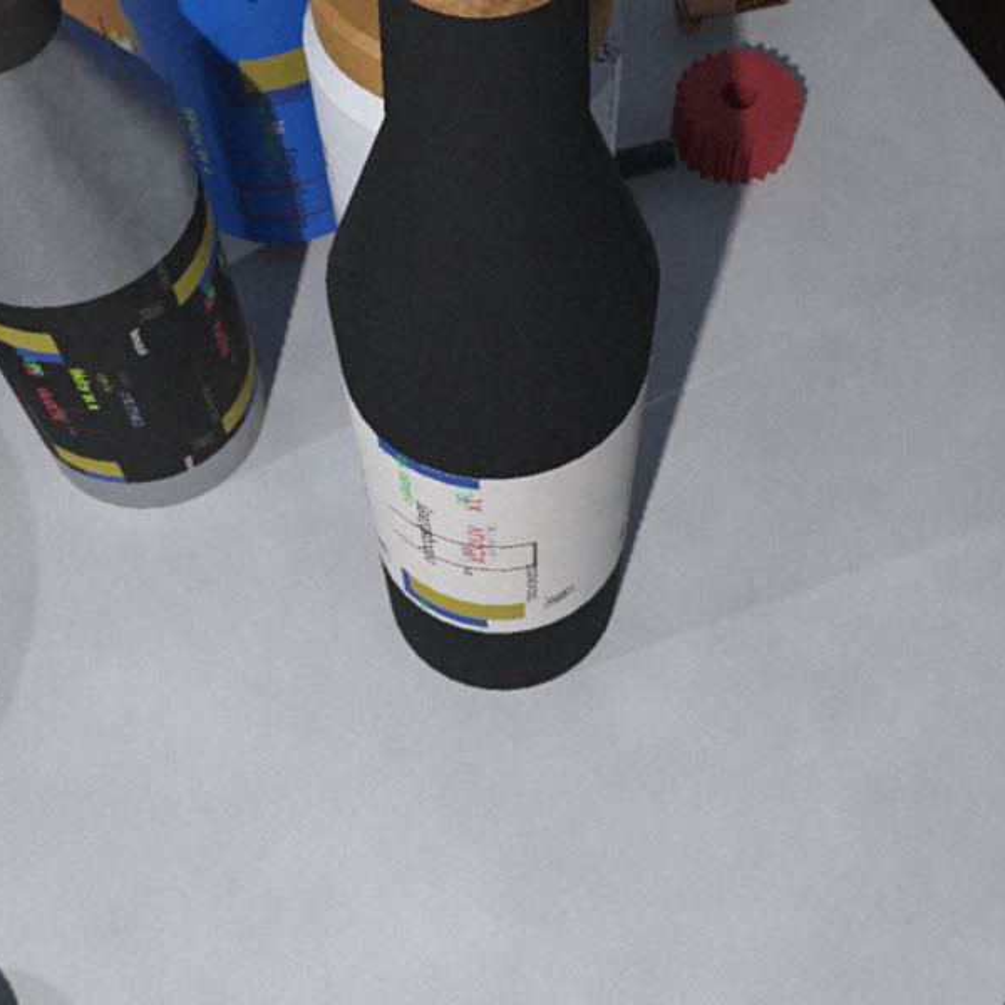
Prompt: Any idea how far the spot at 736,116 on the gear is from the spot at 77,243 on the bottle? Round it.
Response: Around 21cm.

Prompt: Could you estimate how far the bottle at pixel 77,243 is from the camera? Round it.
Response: Around 30cm.

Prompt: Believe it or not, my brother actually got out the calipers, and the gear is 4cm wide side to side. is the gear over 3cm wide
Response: Yep.

